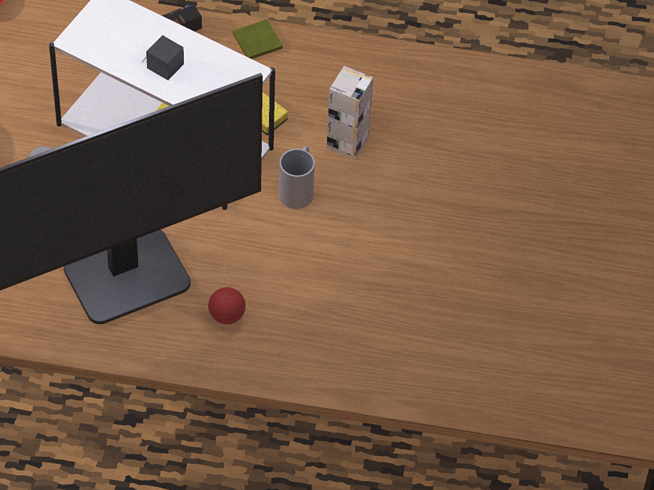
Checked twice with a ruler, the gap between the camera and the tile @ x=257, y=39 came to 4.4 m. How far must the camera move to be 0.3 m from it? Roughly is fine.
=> 4.1 m.
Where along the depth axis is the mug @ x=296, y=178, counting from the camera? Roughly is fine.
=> 4.1 m.
